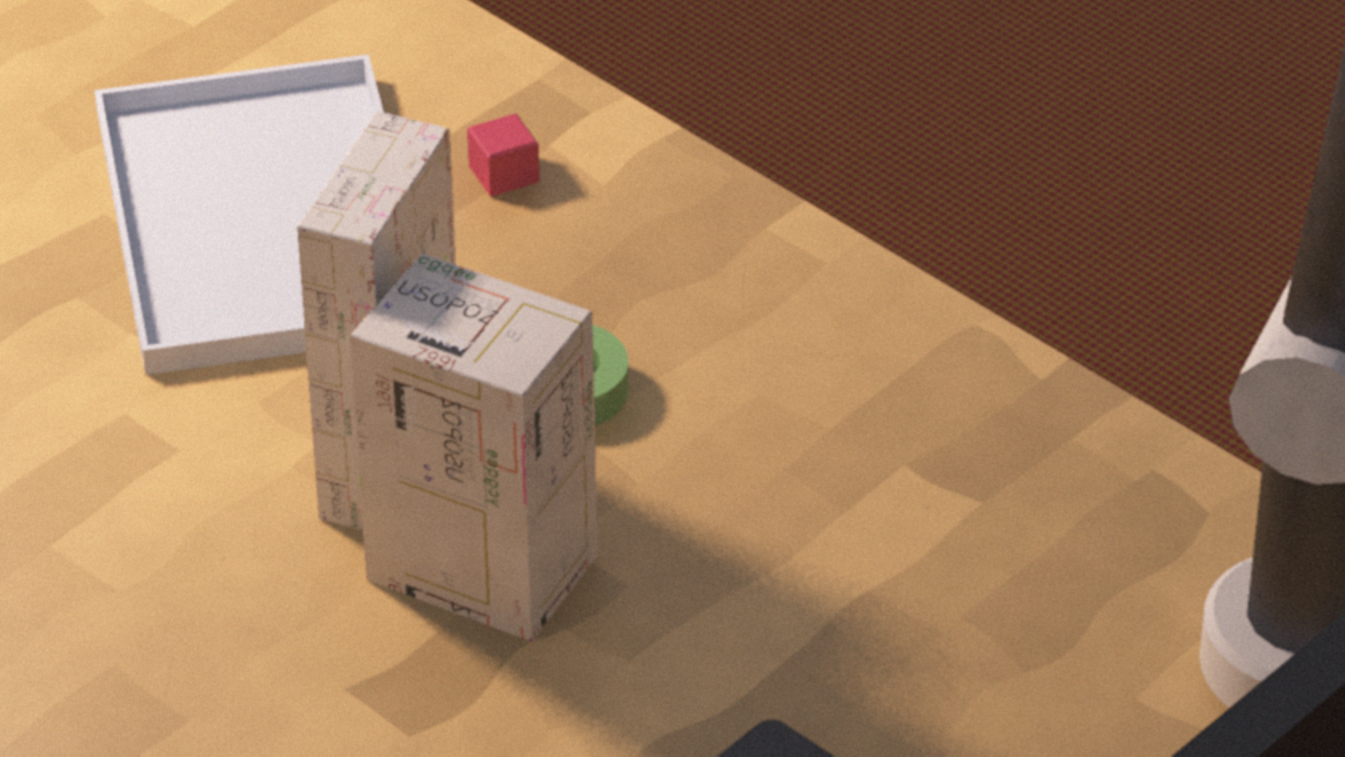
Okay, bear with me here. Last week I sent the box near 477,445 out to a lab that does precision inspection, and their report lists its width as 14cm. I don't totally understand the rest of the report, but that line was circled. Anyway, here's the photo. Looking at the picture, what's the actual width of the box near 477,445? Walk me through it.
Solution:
Real size = 14.0 cm (from the question)
There's nothing to calculate: the width is 14.0 cm.
